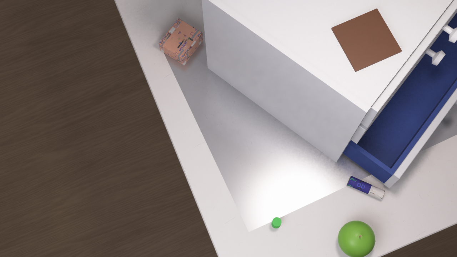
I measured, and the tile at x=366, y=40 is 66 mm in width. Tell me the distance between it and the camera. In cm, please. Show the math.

Actual span = 6.6 cm (given)
Endpoints: (343, 50), (389, 29)
Span in the image = sqrt((389 - 343)^2 + (50 - 29)^2) = 51 px
Focal length ≈ 650 px
Distance from the camera = focal length * actual span / span in the image = 650 * 6.6 / 51 = 84.1 cm
